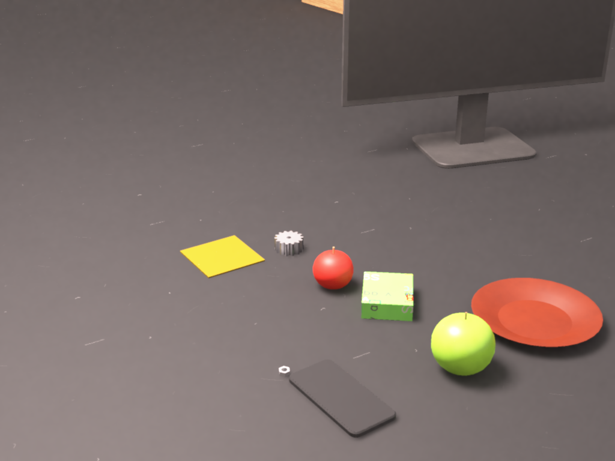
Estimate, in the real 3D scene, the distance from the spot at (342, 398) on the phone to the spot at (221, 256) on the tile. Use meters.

Approx. 0.413m.

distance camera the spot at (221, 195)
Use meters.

Approx. 1.631m.

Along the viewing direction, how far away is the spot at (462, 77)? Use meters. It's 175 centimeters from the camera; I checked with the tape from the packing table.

1.75m.

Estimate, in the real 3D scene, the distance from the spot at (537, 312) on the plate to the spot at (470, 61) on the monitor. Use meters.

Approx. 0.653m.

